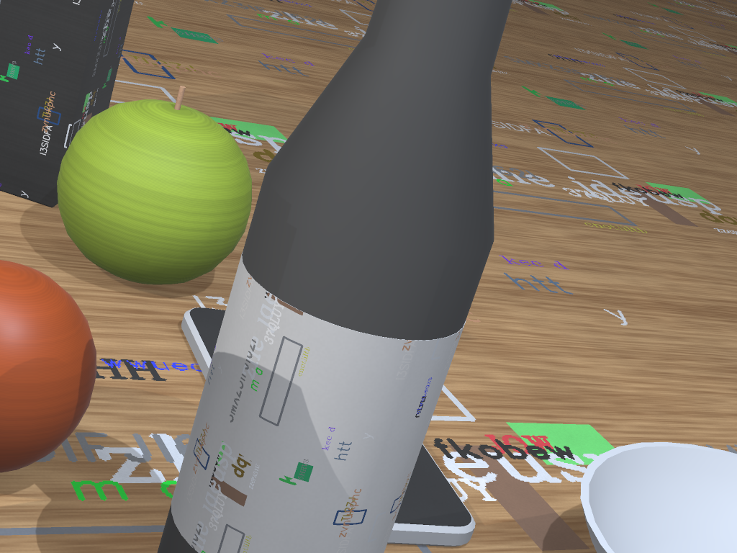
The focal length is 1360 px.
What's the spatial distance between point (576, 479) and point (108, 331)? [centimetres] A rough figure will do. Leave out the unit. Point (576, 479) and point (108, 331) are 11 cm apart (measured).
11
